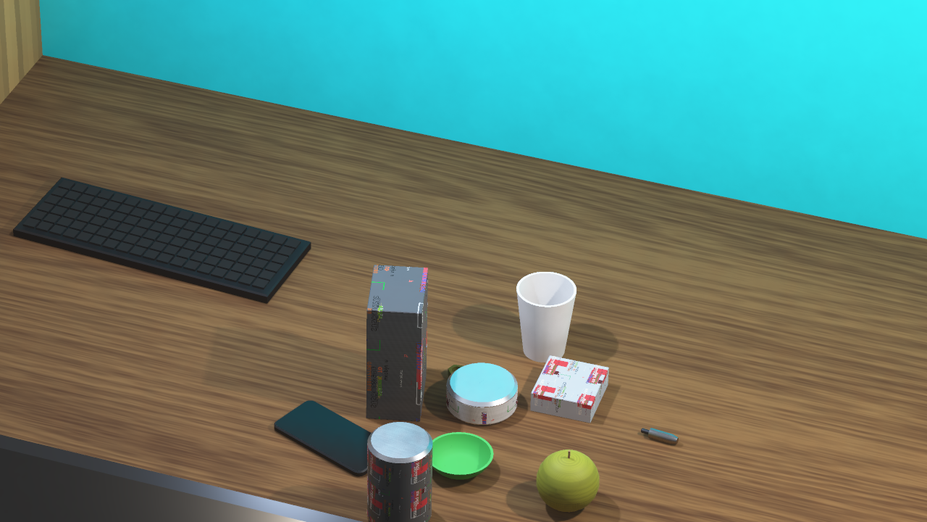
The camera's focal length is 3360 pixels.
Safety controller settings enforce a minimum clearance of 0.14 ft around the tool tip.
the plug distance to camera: 13 ft
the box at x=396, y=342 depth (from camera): 12.9 ft
